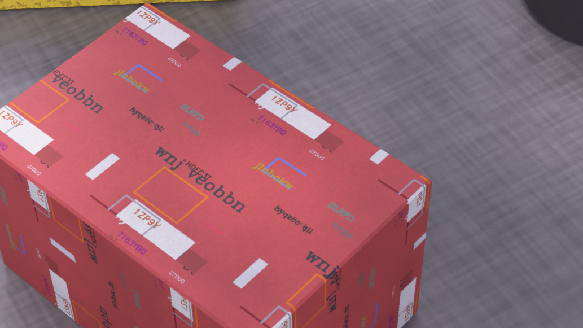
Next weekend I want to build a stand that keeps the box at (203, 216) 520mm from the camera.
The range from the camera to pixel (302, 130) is 397mm.
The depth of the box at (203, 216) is 376mm.
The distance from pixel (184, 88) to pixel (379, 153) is 64mm.
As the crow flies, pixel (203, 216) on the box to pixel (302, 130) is 43mm.
